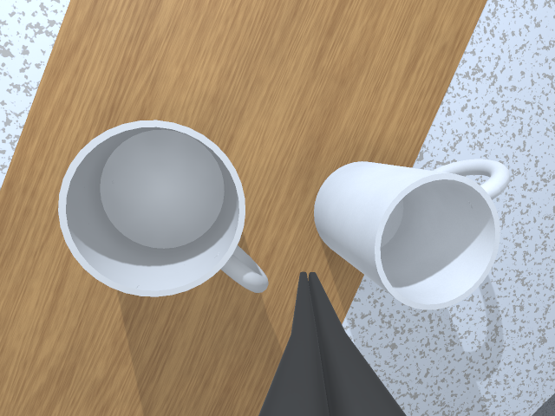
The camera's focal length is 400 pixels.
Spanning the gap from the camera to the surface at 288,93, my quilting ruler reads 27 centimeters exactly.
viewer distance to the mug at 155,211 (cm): 26
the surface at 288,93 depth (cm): 27
